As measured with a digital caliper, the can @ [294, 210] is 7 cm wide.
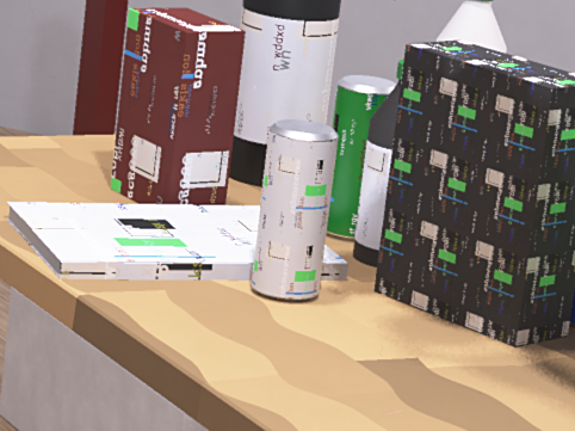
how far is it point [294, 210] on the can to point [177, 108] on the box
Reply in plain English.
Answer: The direct distance between point [294, 210] on the can and point [177, 108] on the box works out to 32 cm.
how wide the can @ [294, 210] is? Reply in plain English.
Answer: Width-wise, the can @ [294, 210] comes in at 7 cm.
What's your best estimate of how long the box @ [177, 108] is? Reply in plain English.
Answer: The longest visible dimension of the box @ [177, 108] is 24 cm.
